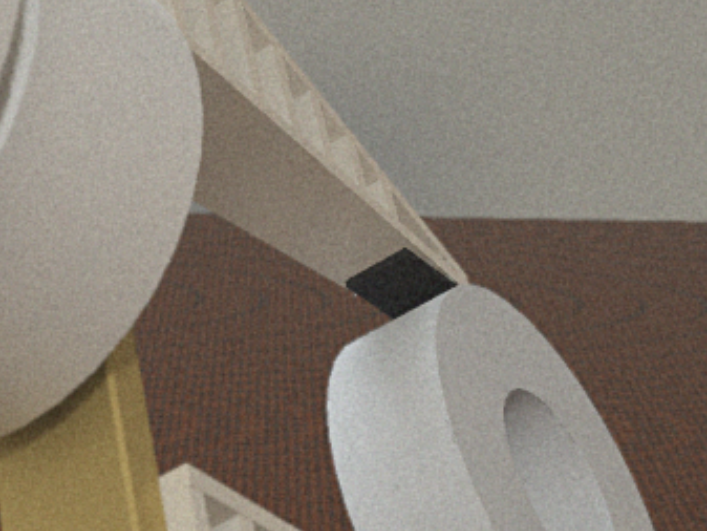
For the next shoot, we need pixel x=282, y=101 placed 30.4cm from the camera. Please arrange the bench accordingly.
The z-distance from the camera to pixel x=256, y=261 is 377.8cm.
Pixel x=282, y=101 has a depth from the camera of 28.8cm.
